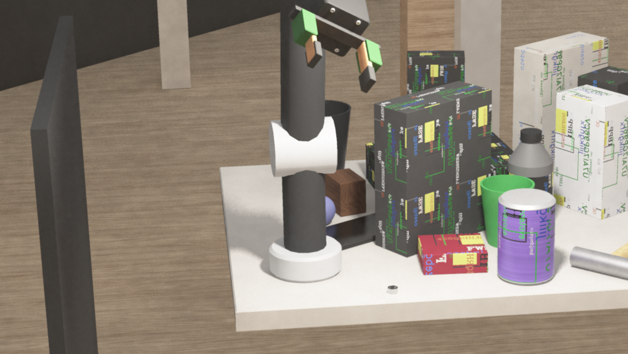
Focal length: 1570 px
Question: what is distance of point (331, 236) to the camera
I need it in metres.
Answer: 2.2 m

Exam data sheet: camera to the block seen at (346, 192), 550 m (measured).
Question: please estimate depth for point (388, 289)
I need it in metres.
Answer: 2.02 m

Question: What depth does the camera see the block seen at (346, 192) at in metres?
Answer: It looks closer to 2.28 m, so I'd double-check that 550 m.

